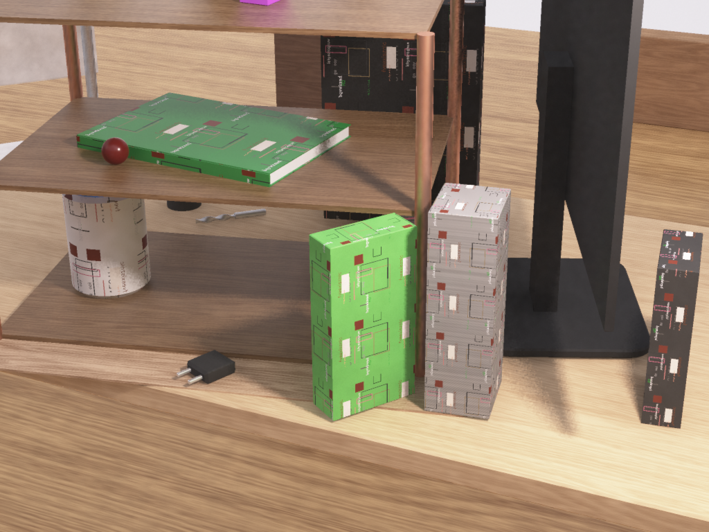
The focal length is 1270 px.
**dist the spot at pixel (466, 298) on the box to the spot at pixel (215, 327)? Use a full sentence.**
The 3D distance between the spot at pixel (466, 298) on the box and the spot at pixel (215, 327) comes to 12.7 in.

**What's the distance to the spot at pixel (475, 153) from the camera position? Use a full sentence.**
The distance between the lens and the spot at pixel (475, 153) is 61.1 in.

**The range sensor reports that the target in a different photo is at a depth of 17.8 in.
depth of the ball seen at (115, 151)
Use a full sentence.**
Relative to the camera, the ball seen at (115, 151) sits at a depth of 50.8 in.

